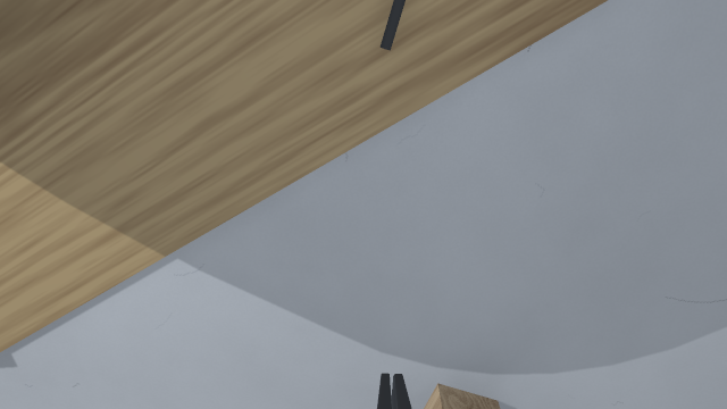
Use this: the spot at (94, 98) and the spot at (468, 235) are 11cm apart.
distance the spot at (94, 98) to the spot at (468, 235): 11cm
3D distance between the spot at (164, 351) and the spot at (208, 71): 9.8cm
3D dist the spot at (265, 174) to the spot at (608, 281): 10.9cm
